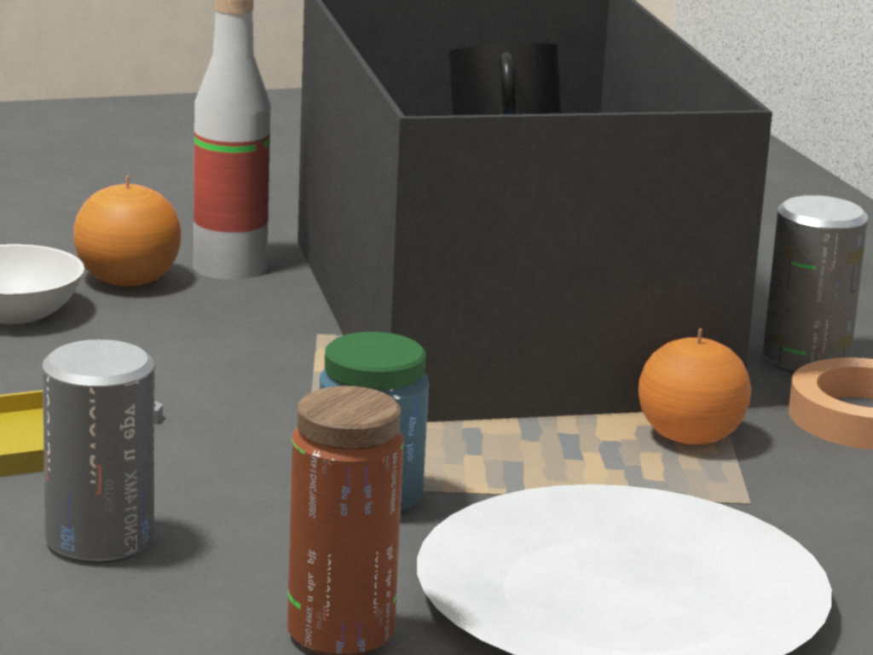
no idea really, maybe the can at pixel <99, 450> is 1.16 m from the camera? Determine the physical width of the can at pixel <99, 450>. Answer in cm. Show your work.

Depth ≈ 139.5 cm
Edge pixels: (43, 451), (153, 451)
Span in the image = 153 - 43 = 110 px
Focal length ≈ 2340 px
Actual span = depth * span in the image / focal length = 139.5 * 110 / 2340 = 6.6 cm
